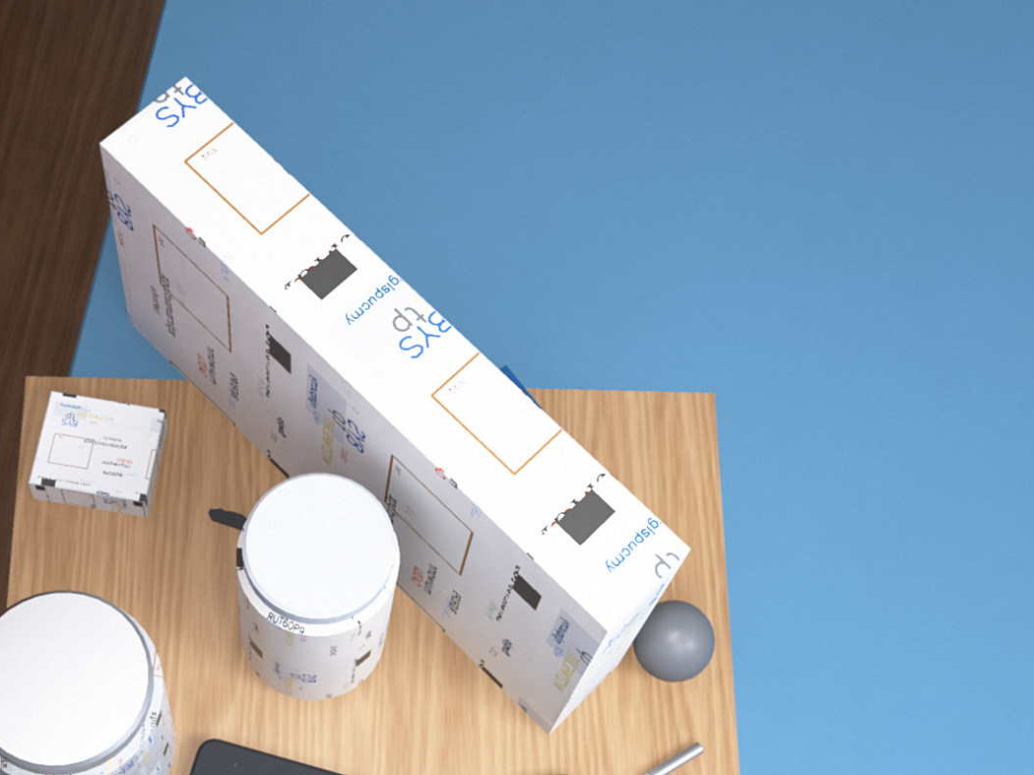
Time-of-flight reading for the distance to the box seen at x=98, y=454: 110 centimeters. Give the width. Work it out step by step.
Depth = 110.0 cm (from the question)
Edge pixels: (39, 444), (158, 464)
Size in pixels = sqrt((158 - 39)^2 + (464 - 444)^2) = 121 px
Focal length ≈ 1950 px
Physical size = depth * size in pixels / focal length = 110.0 * 121 / 1950 = 6.8 cm
